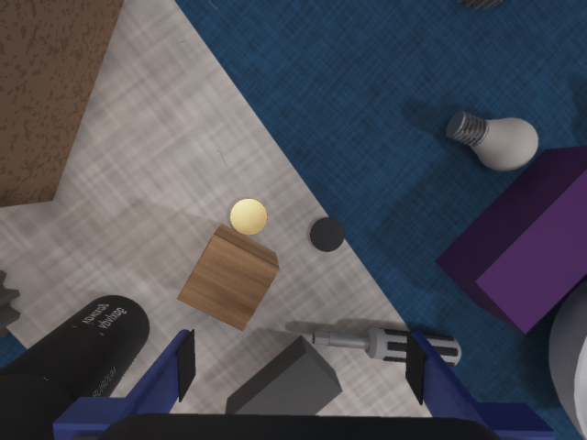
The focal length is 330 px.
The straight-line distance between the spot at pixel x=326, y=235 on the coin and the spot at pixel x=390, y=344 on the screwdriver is 8 centimetres.
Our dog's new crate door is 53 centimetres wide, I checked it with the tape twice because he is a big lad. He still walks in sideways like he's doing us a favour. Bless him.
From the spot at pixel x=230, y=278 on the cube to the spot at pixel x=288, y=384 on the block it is 8.2 centimetres.
